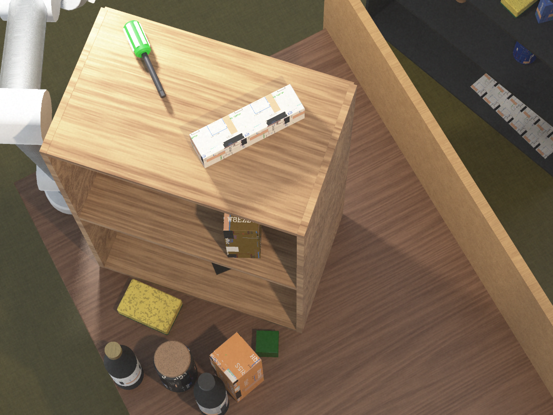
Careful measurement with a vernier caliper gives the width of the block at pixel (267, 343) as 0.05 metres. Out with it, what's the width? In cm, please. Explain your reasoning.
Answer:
True size = 5.0 cm (your figure)
So the width is 5.0 cm.
